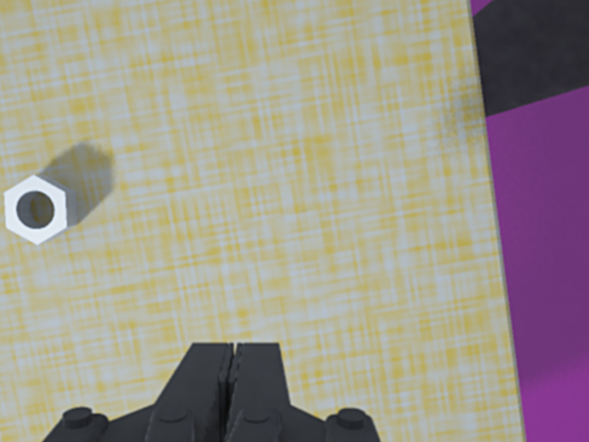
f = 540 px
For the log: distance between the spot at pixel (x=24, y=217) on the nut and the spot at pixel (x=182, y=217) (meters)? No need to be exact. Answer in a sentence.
Going straight from the spot at pixel (x=24, y=217) on the nut to the spot at pixel (x=182, y=217) covers 0.05 meters.

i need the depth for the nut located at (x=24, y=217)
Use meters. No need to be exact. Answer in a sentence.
The z-distance from the camera to the nut located at (x=24, y=217) is 0.17 meters.

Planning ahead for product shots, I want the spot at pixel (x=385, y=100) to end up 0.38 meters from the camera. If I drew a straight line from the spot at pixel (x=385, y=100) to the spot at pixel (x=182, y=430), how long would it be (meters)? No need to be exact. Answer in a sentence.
A string stretched from the spot at pixel (x=385, y=100) to the spot at pixel (x=182, y=430) would measure 0.13 meters.

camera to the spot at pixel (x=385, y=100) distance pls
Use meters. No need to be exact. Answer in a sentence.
Seen from the camera, the spot at pixel (x=385, y=100) lies at a depth of 0.18 meters.

